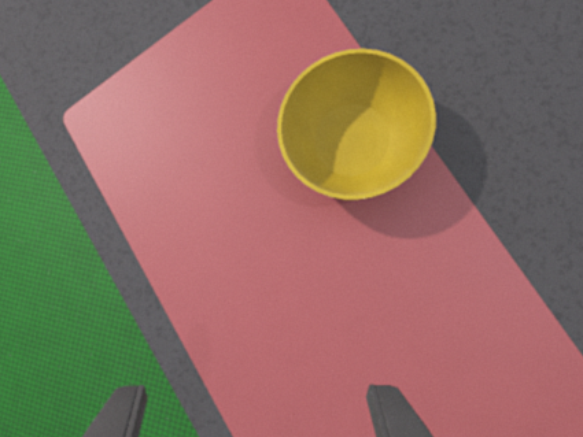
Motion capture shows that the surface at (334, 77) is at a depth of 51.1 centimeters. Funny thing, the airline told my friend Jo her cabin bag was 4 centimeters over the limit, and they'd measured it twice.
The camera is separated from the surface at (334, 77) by 51.1 centimeters.
